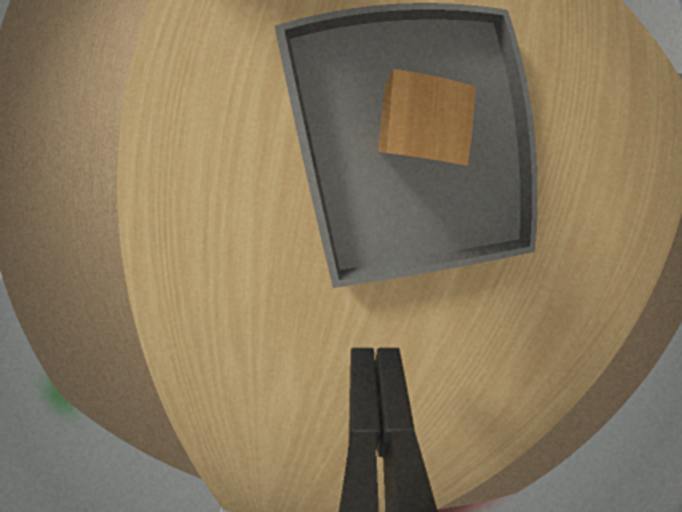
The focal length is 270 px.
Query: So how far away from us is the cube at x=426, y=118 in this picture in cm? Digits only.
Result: 8.5
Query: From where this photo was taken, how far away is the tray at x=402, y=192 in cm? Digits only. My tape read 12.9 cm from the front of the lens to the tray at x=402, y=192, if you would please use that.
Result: 12.9
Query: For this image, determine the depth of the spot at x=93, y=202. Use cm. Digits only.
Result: 102.3
